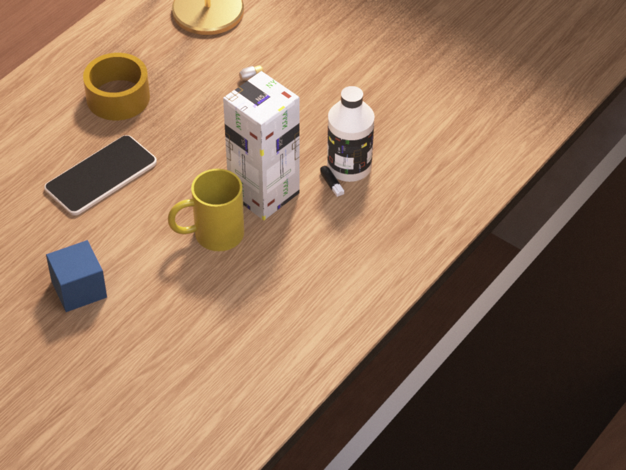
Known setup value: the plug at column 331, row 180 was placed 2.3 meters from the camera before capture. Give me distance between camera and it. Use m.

2.3

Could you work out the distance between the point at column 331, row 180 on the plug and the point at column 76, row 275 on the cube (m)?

0.43

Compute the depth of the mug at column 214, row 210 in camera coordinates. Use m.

2.16

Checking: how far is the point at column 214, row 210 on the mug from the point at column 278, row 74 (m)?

0.4

